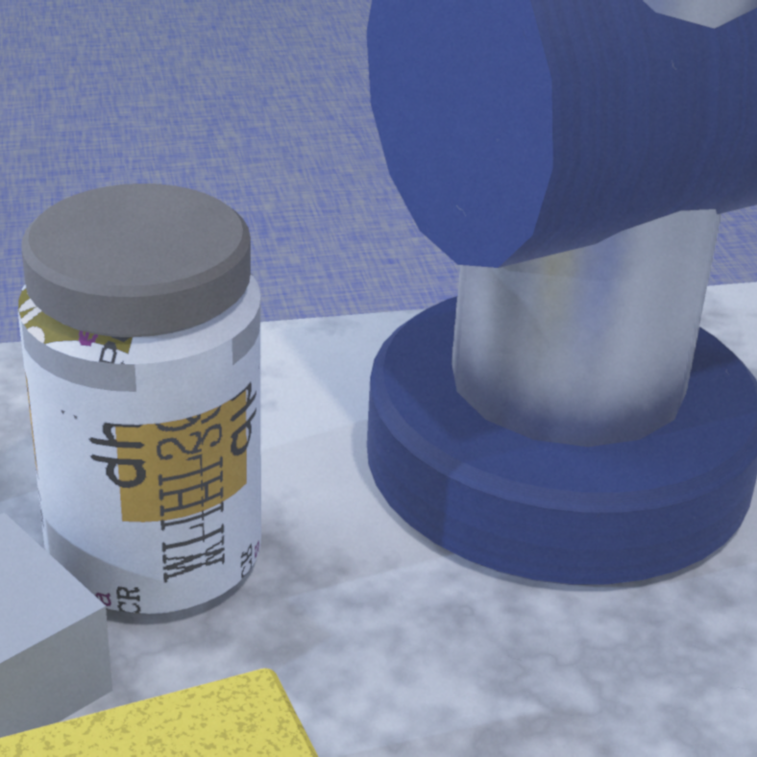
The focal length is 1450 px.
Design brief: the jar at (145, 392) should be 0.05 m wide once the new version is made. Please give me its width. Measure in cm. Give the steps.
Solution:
Depth: about 39.1 cm
Opposite edges: (28, 400), (261, 396)
Size in pixels = sqrt((261 - 28)^2 + (400 - 396)^2) = 233 px
True size = depth * size in pixels / focal length = 39.1 * 233 / 1450 = 6.3 cm
